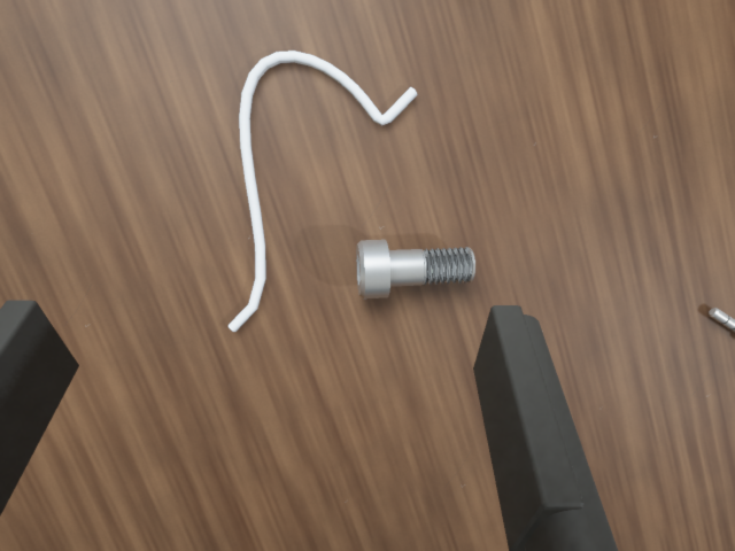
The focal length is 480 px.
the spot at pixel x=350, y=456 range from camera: 28.3 centimetres
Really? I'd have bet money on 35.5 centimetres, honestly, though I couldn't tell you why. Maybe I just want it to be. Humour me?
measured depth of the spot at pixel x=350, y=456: 28.3 centimetres
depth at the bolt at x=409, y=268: 24.5 centimetres
